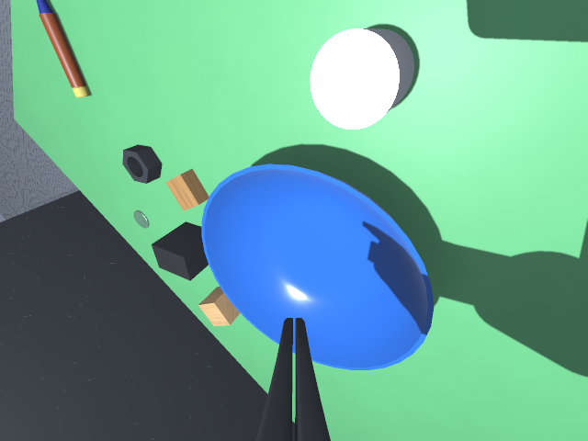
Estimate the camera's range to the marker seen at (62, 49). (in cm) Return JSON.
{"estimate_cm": 26.1}
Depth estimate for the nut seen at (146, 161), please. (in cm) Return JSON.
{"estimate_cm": 27.7}
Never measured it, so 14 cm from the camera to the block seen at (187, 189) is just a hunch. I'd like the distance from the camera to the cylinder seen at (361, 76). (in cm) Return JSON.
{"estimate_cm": 13}
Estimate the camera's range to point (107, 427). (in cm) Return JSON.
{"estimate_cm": 54.8}
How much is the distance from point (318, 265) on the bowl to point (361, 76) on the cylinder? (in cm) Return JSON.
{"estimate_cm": 15.8}
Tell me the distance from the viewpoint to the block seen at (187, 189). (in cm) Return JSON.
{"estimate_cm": 26.6}
